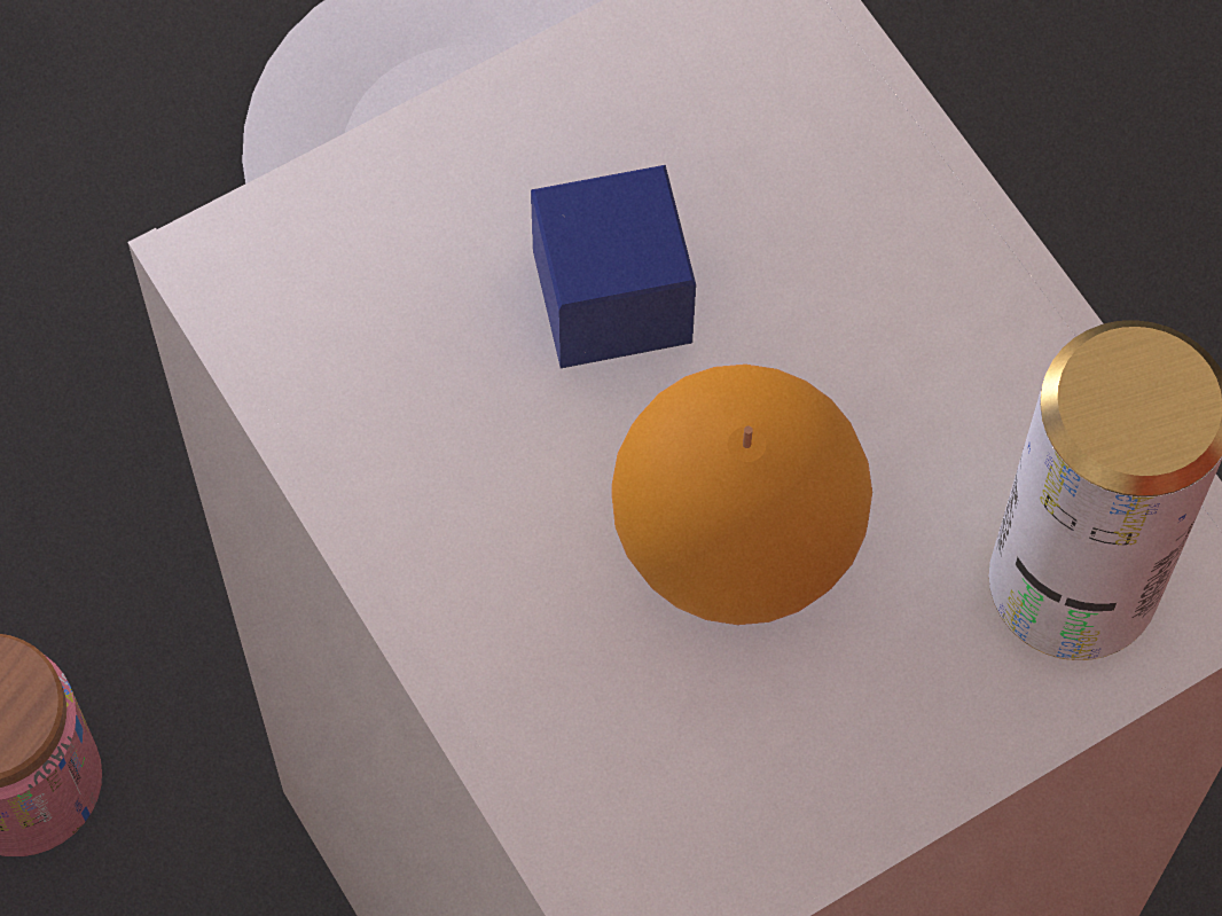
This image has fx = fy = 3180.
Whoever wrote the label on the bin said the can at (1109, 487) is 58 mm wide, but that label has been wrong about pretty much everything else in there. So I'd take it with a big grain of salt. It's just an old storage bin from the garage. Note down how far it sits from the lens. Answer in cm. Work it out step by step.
Actual size ≈ 5.1 cm
Endpoints: (1019, 464), (1196, 517)
Size in pixels = √((1196 − 1019)² + (517 − 464)²) = 185 px
Distance = focal length × actual size ÷ size in pixels = 3180 × 5.1 ÷ 185 = 87.7 cm
